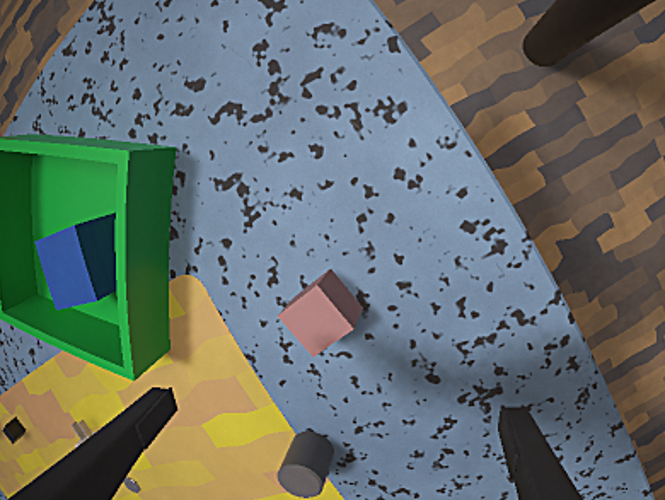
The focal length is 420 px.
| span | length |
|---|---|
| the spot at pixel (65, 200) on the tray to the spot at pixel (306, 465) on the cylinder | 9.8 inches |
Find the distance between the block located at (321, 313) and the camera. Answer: approx. 8.3 inches
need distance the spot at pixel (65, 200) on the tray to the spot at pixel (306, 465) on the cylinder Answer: 9.8 inches
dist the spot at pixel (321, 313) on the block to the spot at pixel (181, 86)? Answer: approx. 6.2 inches
